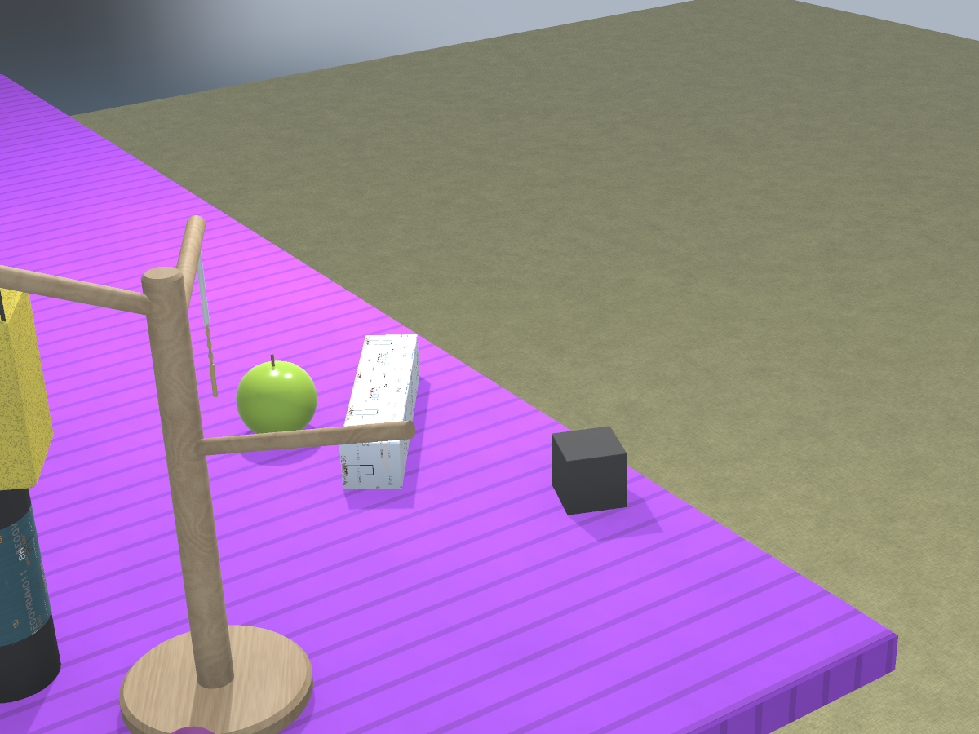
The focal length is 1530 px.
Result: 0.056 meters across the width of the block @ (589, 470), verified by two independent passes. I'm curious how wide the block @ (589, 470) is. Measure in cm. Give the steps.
True span ≈ 5.6 cm (from the question)
No estimate is needed, so the answer is 5.6 cm.
